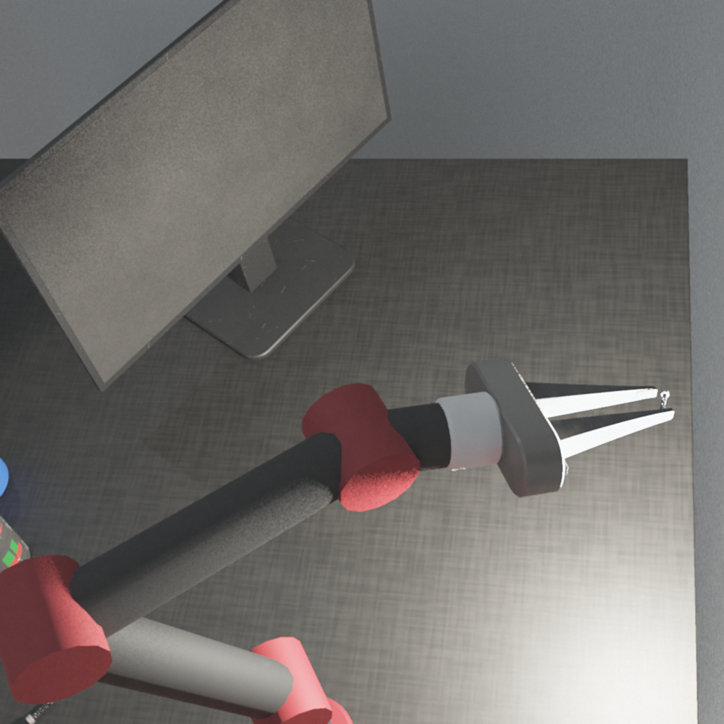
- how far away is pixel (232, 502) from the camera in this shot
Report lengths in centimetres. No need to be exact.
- around 86 cm
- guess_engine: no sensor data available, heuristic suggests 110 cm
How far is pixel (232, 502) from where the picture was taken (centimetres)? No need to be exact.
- around 86 cm
